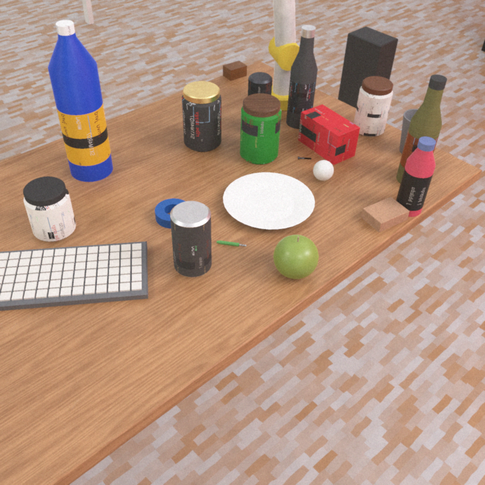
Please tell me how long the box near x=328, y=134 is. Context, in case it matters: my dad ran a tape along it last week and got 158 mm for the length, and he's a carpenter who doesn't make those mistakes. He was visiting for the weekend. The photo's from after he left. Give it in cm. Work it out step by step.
True size = 15.8 cm (from the question)
So the length is 15.8 cm.
